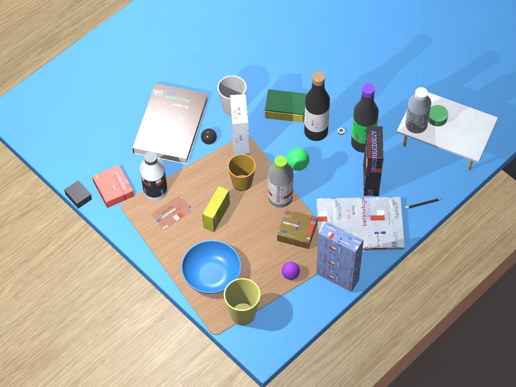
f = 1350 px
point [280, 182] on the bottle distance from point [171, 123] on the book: 1.2 feet.
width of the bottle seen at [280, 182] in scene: 0.2 feet.
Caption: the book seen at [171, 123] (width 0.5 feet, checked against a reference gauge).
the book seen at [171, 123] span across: 0.5 feet.
